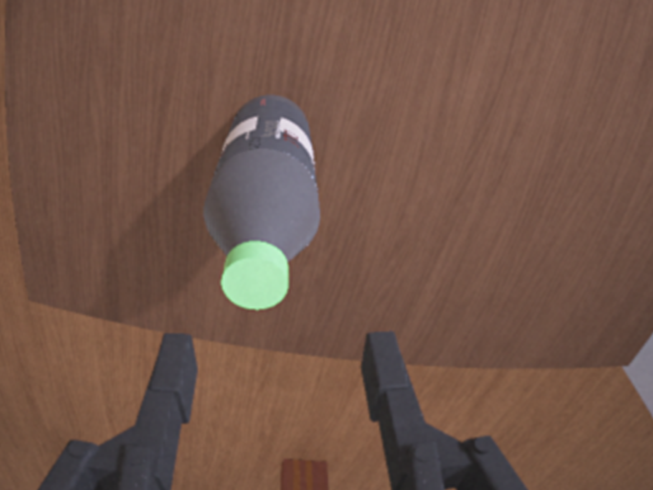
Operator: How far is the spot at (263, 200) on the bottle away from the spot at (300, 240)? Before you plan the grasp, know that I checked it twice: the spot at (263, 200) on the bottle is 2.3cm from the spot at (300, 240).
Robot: 2.3cm
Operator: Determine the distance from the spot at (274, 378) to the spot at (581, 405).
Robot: 117.7cm
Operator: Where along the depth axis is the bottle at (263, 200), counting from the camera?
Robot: 16.7cm
